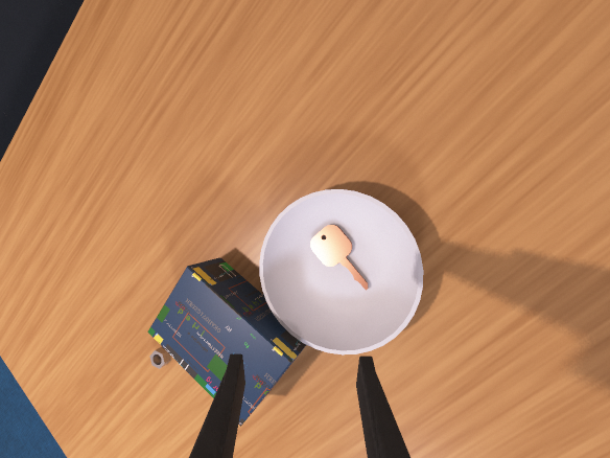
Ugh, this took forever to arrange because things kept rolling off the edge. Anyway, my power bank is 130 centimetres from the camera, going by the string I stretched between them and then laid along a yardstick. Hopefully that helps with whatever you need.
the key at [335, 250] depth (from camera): 26.6 centimetres
